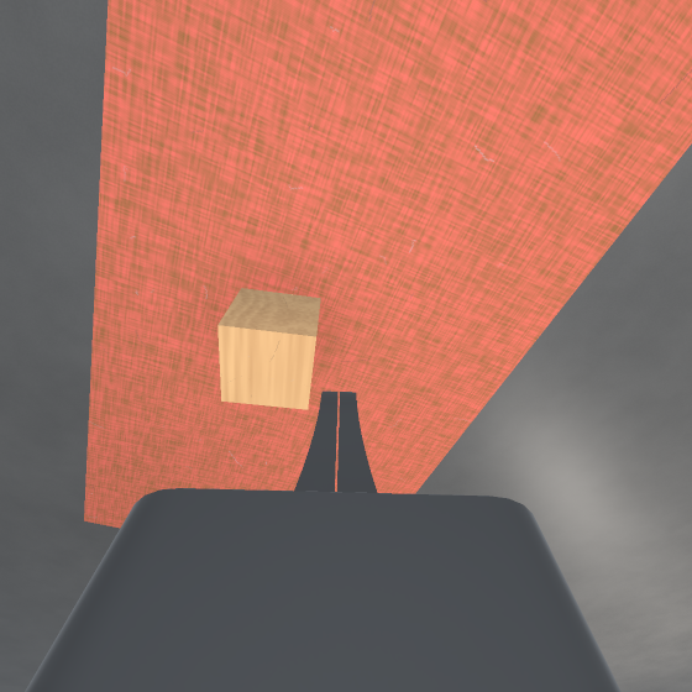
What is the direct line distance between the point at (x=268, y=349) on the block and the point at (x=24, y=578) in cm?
~38.3 centimeters
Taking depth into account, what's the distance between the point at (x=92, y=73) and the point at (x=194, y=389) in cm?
~15.5 centimeters
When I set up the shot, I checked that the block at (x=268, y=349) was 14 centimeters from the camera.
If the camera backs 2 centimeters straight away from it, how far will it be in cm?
16 centimeters
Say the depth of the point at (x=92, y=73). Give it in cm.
~12.5 centimeters
